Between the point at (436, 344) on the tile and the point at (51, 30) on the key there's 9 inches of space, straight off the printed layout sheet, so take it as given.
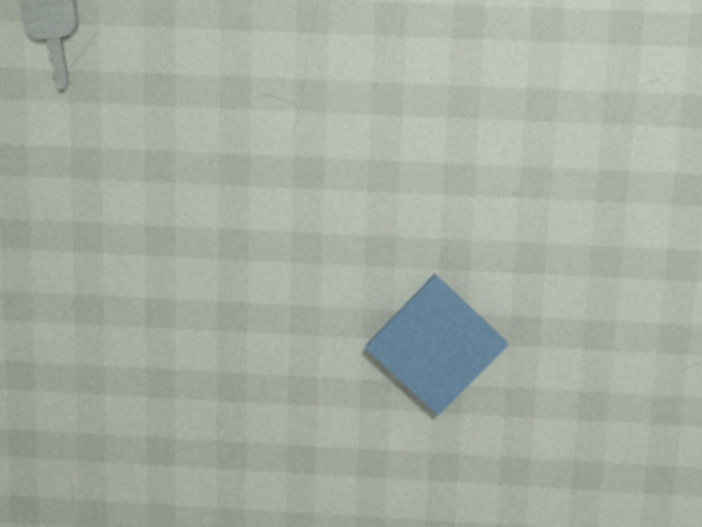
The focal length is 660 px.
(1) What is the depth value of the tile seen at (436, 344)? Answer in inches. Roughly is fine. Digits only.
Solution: 12
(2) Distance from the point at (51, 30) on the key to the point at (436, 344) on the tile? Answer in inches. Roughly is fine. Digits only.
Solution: 9
